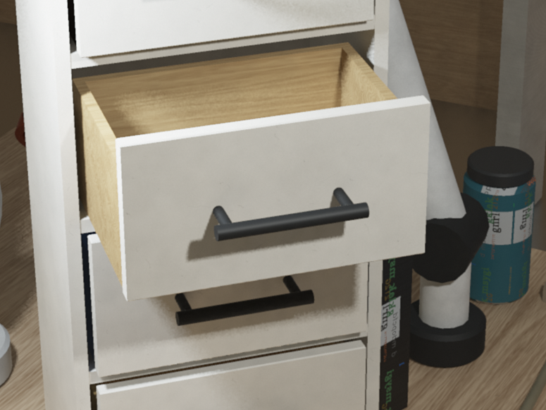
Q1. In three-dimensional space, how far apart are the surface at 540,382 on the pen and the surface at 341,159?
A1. 0.5 meters.

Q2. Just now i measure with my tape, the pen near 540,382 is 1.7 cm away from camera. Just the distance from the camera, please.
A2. About 1.7 meters, going by the photo. Is 1.7 cm a typo?

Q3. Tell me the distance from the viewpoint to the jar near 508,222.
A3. 1.8 meters.

